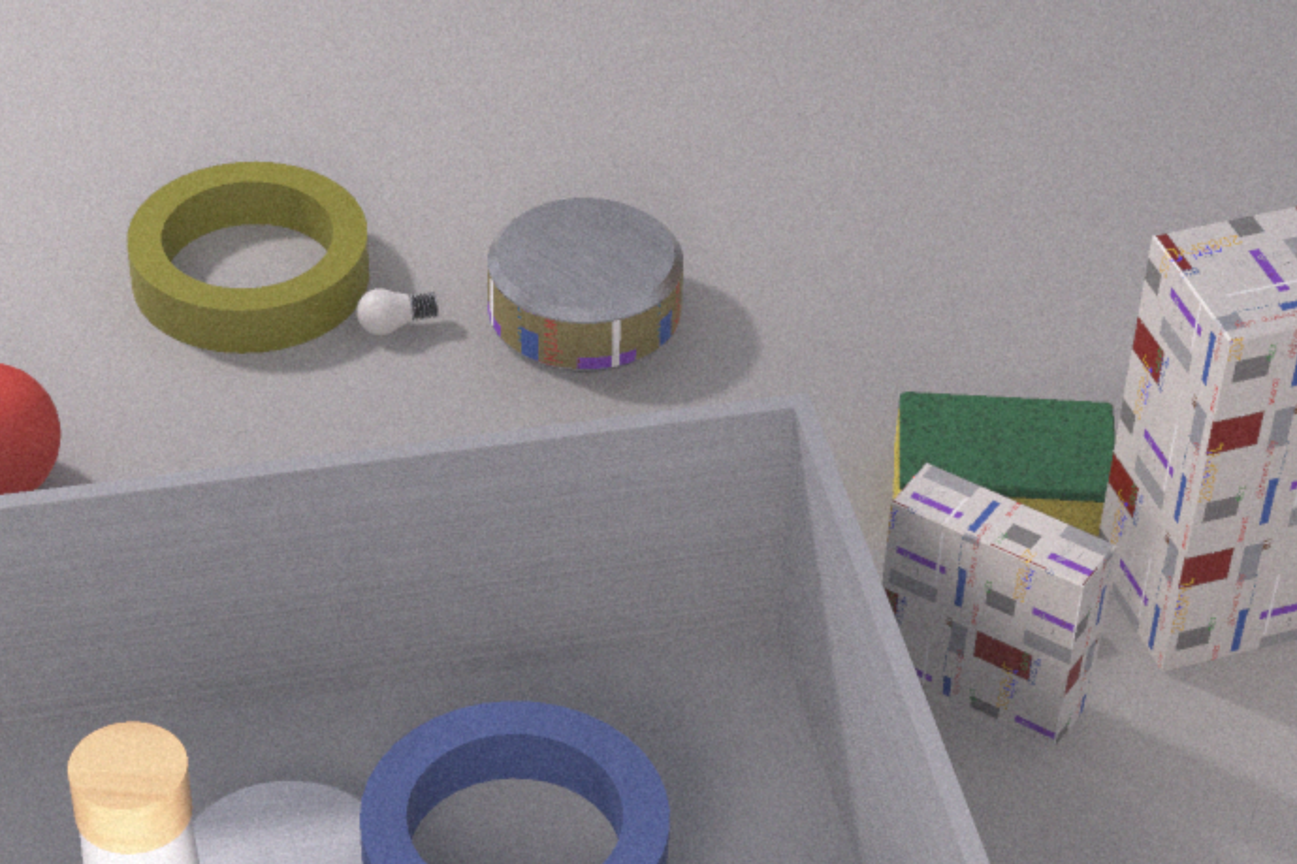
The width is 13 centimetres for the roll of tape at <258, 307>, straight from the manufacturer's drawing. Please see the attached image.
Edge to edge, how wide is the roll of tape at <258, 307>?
13 centimetres
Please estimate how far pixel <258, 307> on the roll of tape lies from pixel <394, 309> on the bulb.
7.3 centimetres
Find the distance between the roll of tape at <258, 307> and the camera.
168.2 centimetres
